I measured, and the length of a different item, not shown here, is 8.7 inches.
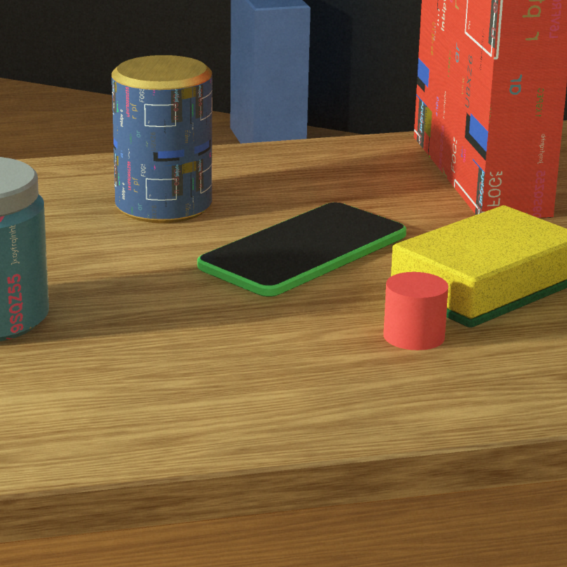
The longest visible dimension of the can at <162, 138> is 4.9 inches.
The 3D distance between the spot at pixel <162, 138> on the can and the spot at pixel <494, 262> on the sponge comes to 10.3 inches.
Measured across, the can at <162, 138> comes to 2.9 inches.
